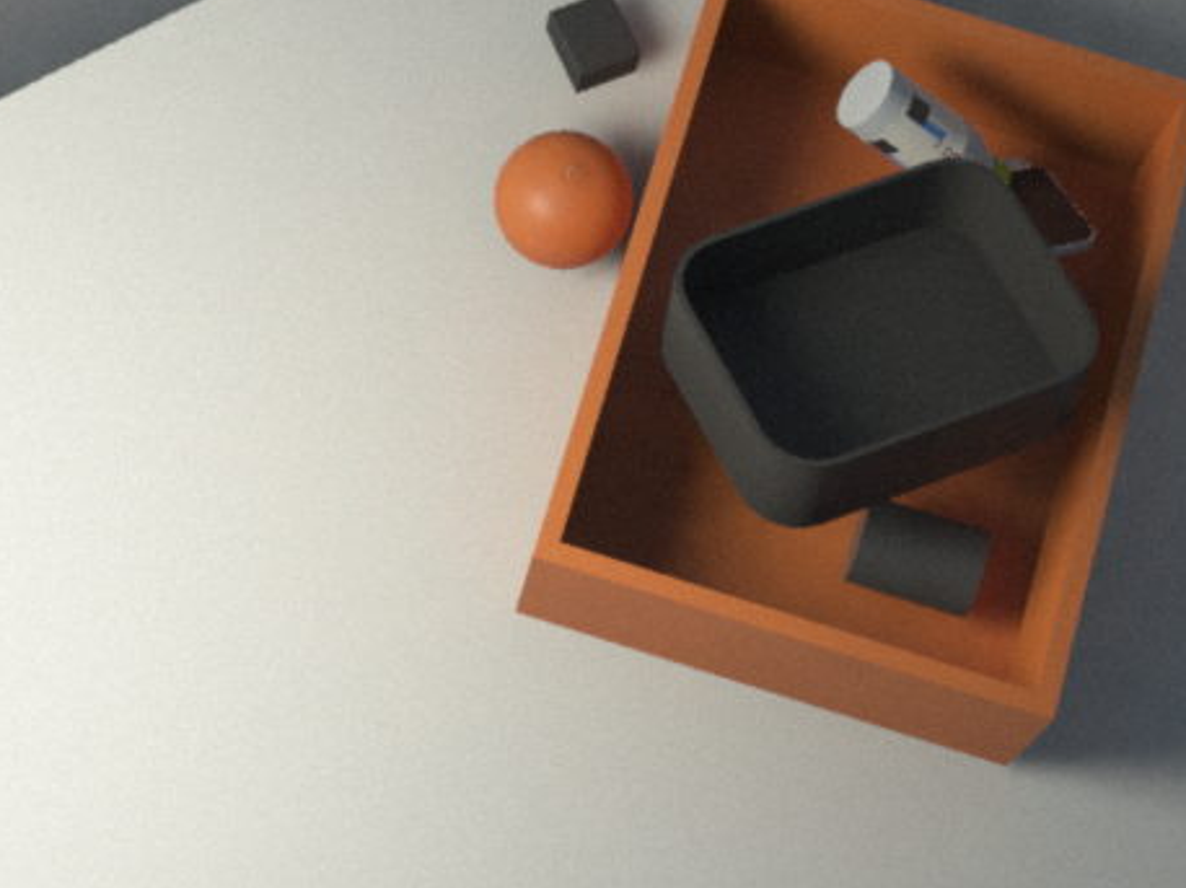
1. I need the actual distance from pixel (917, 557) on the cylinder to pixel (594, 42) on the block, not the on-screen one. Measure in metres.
0.38 m
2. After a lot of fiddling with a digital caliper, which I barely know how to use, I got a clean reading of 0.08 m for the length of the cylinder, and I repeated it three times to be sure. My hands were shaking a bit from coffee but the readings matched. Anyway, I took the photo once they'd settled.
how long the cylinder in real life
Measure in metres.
0.08 m
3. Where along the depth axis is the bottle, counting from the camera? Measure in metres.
2.09 m
